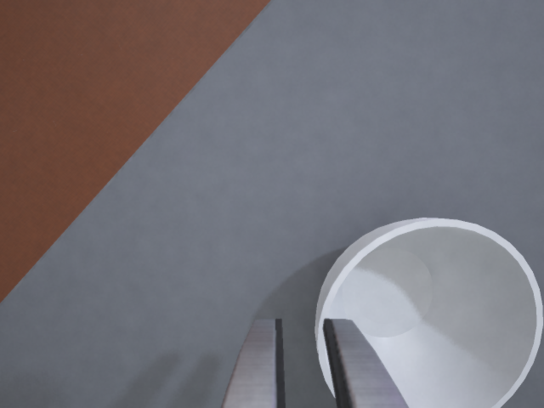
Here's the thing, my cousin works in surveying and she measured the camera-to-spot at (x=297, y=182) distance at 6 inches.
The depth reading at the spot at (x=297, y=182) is 6 inches.
